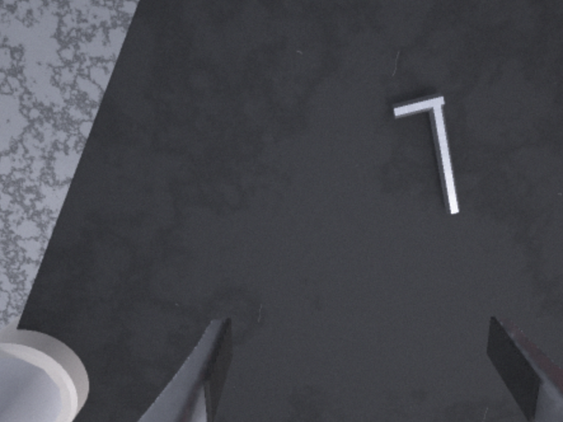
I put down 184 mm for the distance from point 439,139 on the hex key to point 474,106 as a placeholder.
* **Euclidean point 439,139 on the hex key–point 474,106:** 33 mm
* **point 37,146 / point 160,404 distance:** 1287 mm
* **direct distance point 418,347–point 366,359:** 42 mm
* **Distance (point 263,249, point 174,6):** 171 mm
